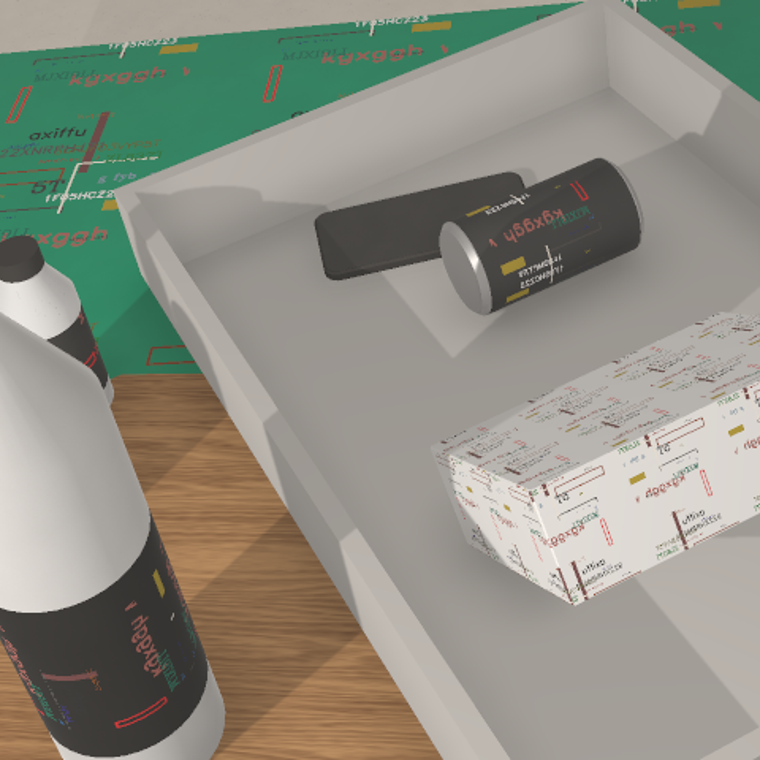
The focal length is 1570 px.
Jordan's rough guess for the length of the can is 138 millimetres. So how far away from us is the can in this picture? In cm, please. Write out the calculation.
Physical size ≈ 13.2 cm
Edges: (448, 276), (636, 195)
Size in pixels = √((636 − 448)² + (276 − 195)²) = 205 px
Distance from the camera = focal length × physical size ÷ size in pixels = 1570 × 13.2 ÷ 205 = 101.1 cm
